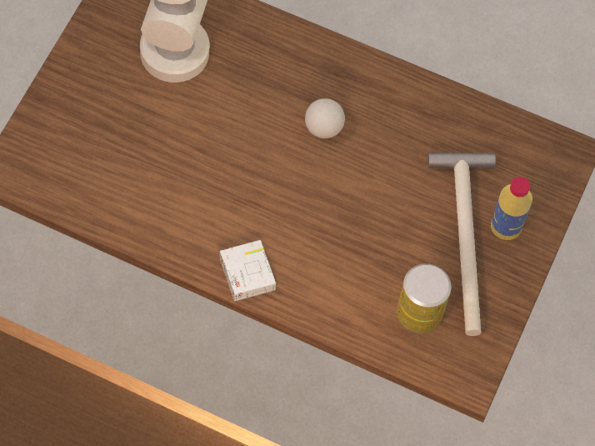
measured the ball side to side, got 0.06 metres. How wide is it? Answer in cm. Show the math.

Physical size: about 6.0 cm (from the question)
No estimate is needed, so the answer is 6.0 cm.
